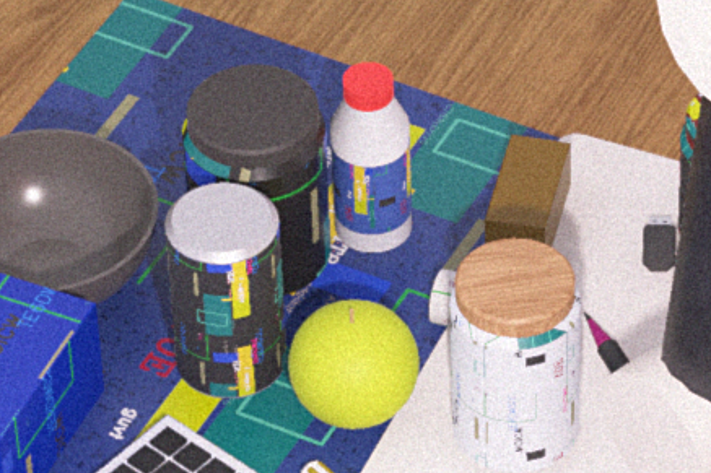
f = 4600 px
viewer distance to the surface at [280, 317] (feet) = 8.9
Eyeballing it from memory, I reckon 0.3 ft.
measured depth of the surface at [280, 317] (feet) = 8.9
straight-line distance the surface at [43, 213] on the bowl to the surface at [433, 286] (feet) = 0.8
